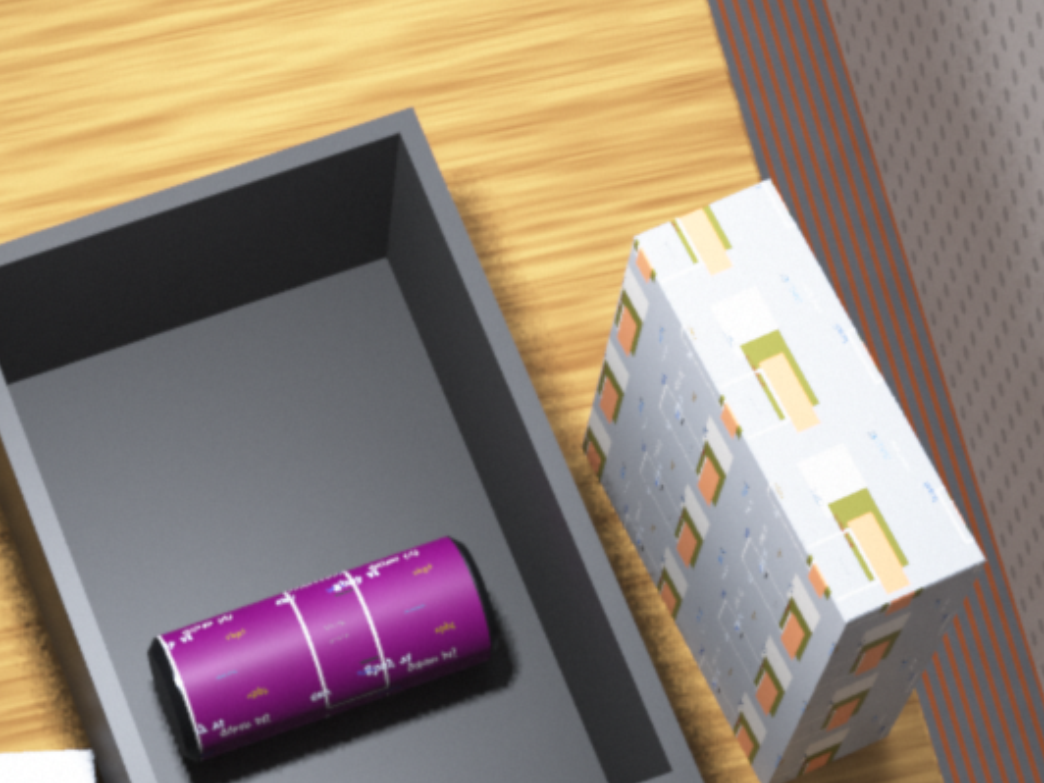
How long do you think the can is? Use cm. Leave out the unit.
14
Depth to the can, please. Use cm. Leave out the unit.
149
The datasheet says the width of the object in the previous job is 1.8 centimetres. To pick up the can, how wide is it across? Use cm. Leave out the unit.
5
